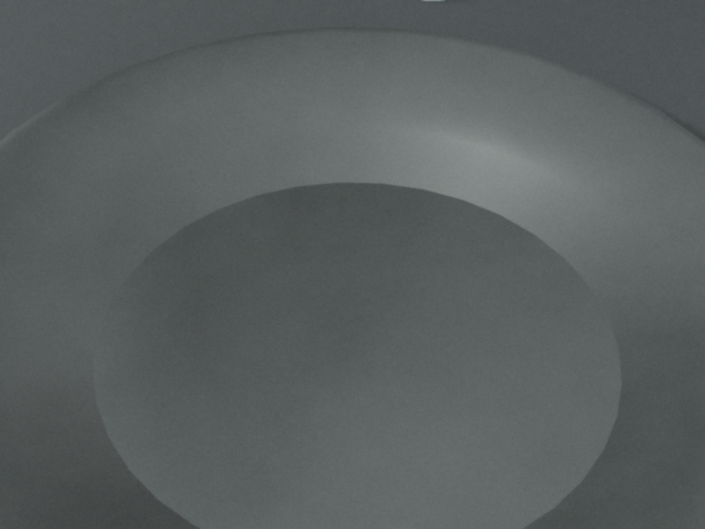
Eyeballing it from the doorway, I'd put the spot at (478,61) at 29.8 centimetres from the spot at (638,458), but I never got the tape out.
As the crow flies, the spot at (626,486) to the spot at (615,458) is 1.3 centimetres.
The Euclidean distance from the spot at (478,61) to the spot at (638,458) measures 16.5 centimetres.
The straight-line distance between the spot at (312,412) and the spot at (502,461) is 5.7 centimetres.
